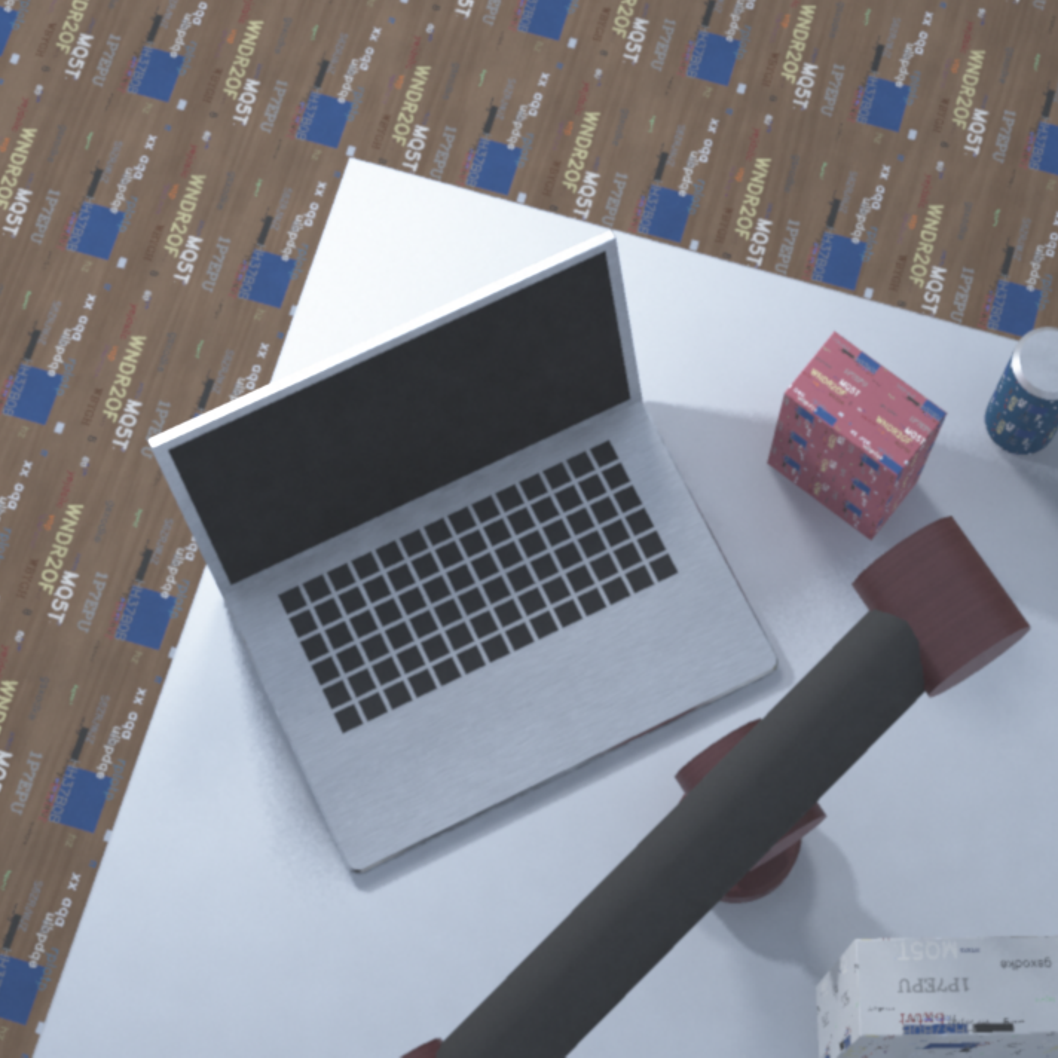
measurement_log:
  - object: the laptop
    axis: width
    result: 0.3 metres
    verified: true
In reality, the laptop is 0.3 metres wide.
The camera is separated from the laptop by 1.7 metres.
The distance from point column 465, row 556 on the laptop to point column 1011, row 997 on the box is 0.5 metres.
